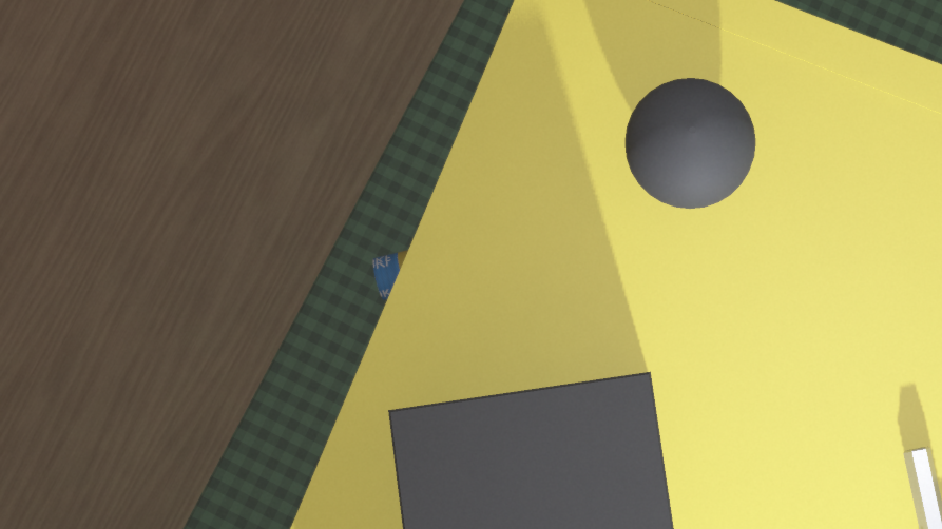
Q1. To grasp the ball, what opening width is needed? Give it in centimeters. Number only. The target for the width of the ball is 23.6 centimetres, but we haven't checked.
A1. 4.3

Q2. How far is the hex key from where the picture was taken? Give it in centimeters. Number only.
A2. 51.8

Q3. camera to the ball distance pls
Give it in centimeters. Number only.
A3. 50

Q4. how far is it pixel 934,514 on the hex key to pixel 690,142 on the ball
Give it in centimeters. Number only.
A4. 15

